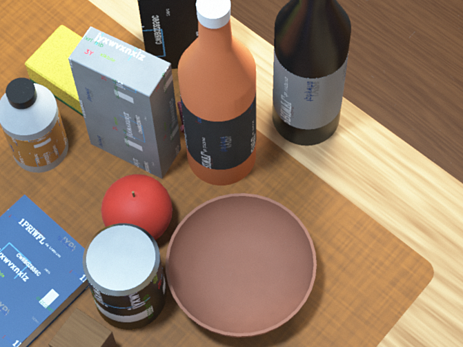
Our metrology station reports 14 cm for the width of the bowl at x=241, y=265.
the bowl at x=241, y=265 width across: 14 cm.
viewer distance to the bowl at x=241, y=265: 117 cm.
